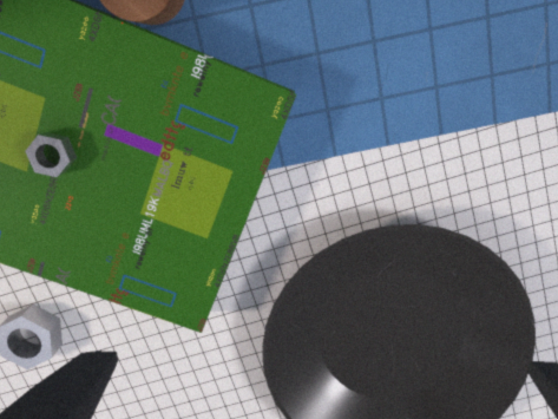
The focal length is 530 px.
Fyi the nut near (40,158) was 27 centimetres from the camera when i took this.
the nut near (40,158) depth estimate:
27 centimetres.
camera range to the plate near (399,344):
33.3 centimetres.
